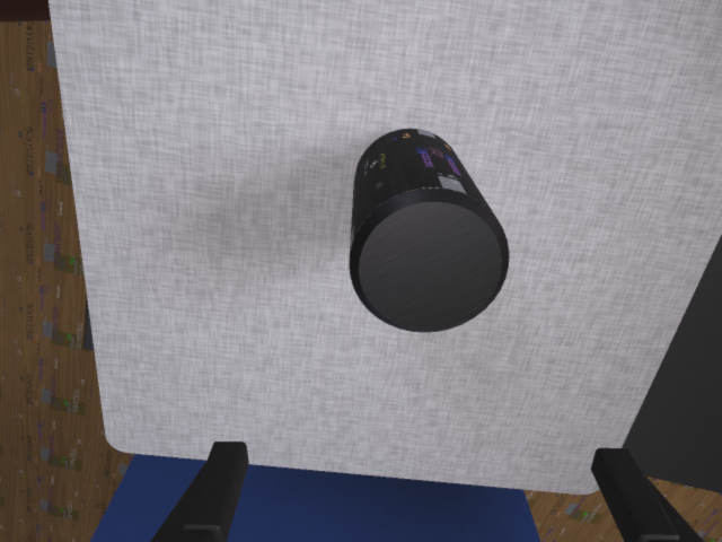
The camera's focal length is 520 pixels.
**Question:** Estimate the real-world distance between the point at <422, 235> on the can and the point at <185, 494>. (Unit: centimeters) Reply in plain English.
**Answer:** A string stretched from the point at <422, 235> on the can to the point at <185, 494> would measure 13 centimeters.

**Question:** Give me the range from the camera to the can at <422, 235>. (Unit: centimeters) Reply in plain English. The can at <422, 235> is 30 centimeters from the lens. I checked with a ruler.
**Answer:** Relative to the camera, the can at <422, 235> sits at a depth of 30 centimeters.

